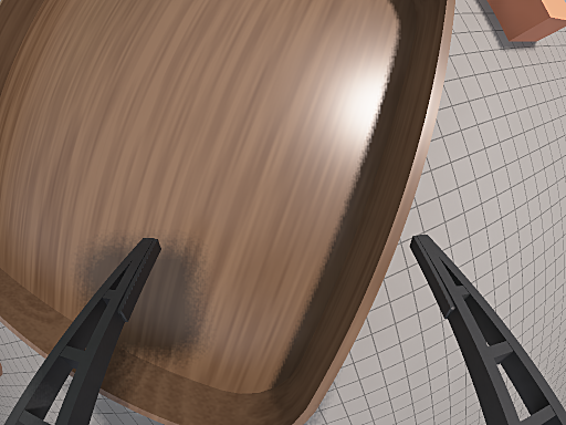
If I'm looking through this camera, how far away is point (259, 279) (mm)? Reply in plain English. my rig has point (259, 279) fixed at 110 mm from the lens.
Measured from the camera, point (259, 279) is 110 mm away.
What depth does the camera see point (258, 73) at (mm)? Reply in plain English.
The z-distance from the camera to point (258, 73) is 103 mm.
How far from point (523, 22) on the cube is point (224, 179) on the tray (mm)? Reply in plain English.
A string stretched from point (224, 179) on the tray to point (523, 22) on the cube would measure 184 mm.
